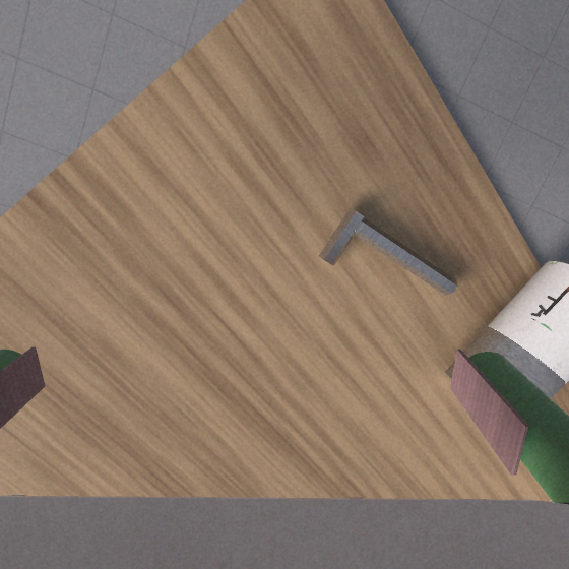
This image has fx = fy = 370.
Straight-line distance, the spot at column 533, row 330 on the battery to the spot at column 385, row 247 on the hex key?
6.1 cm
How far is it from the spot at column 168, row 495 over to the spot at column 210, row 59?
18 cm
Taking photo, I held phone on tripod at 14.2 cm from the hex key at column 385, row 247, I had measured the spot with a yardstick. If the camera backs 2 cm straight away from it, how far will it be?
16.2 cm
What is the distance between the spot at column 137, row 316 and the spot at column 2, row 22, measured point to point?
10.7 cm
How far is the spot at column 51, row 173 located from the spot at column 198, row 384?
9.7 cm
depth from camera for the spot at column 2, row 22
12 cm
